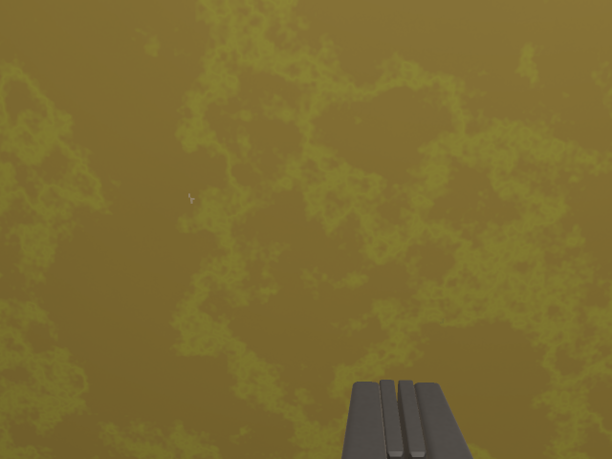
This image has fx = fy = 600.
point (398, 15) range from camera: 173 mm
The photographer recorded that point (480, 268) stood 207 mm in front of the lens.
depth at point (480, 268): 207 mm
